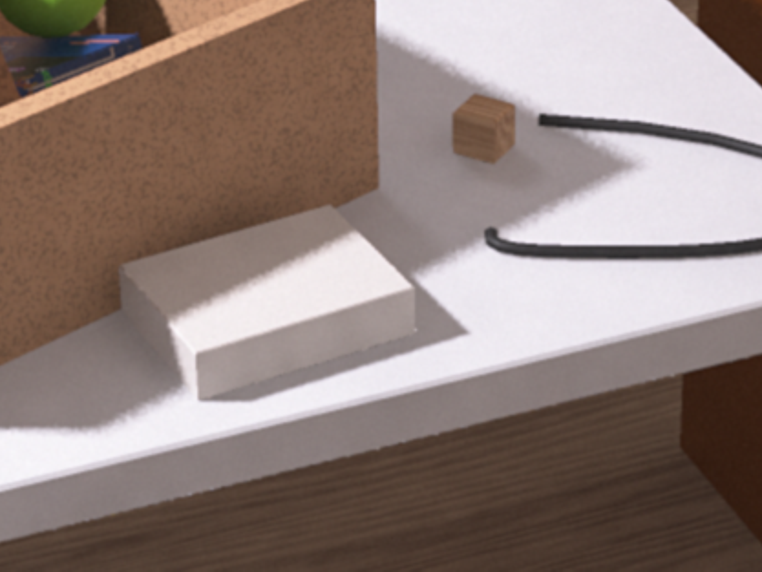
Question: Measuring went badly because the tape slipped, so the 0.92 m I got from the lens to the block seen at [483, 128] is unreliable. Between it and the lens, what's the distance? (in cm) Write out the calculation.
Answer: True size: about 3.0 cm
Edges: (454, 128), (514, 128)
Size in the image = 514 - 454 = 60 px
Focal length: about 3090 px
Depth = focal length * true size / size in the image = 3090 * 3.0 / 60 = 154.5 cm
